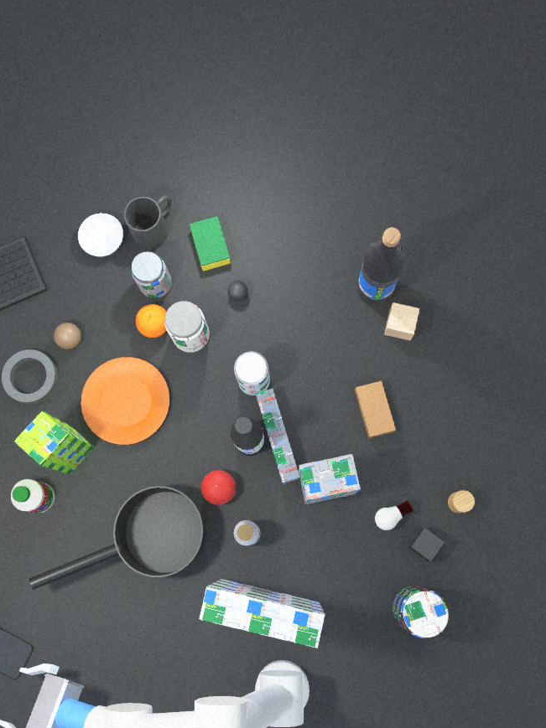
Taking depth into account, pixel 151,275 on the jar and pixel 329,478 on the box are 2 feet apart.
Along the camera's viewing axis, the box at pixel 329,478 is 5 feet out.
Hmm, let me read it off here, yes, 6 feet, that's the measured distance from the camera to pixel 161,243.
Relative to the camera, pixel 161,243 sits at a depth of 6 feet.
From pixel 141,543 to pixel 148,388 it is 1 foot.
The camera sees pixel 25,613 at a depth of 5 feet.
